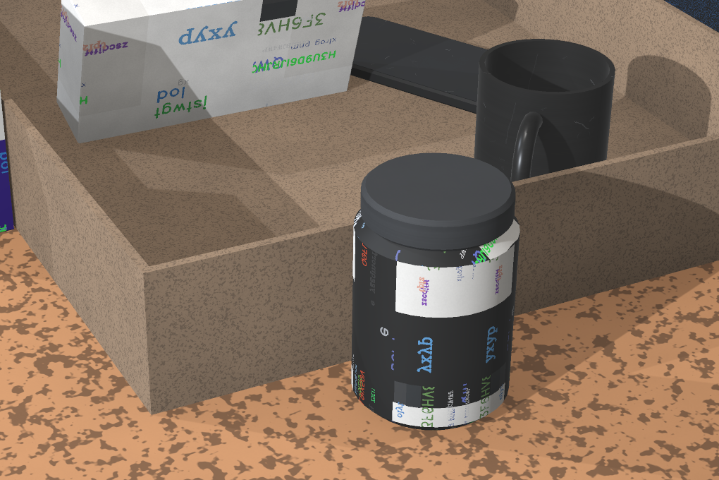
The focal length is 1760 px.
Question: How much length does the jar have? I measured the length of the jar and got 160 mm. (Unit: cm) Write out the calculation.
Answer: Physical span = 16.0 cm, as given
So the length is 16.0 cm.
